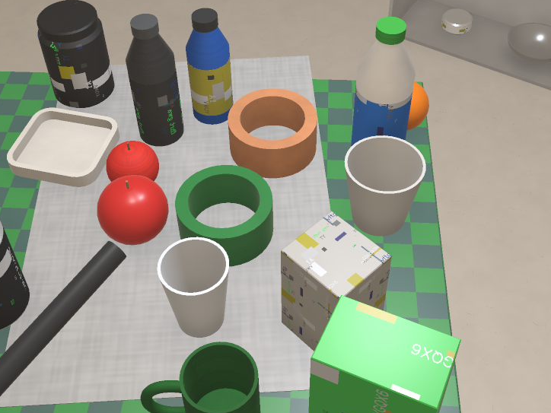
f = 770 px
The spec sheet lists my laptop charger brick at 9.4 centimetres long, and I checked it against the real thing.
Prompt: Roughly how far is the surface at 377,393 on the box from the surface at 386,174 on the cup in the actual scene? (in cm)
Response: 34.4 centimetres.

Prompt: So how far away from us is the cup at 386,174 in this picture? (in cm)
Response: 85.5 centimetres.

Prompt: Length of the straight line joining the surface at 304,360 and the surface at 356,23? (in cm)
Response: 165.7 centimetres.

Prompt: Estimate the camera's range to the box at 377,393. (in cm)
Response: 55.9 centimetres.

